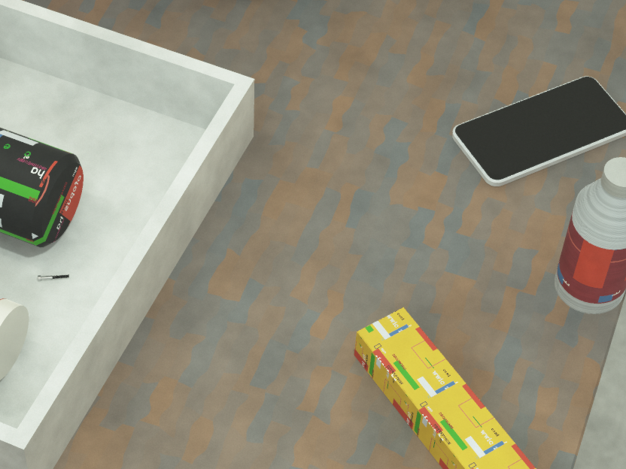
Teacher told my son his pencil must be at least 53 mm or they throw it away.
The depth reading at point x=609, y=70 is 1478 mm.
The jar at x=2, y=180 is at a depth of 1266 mm.
